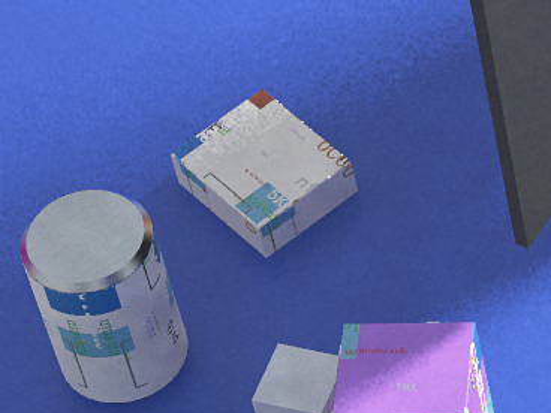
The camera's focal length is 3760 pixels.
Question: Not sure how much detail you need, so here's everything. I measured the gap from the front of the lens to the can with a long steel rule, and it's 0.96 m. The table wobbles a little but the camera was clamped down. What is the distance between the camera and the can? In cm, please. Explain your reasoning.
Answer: Distance ≈ 96.0 cm (given)
So the depth is 96.0 cm.
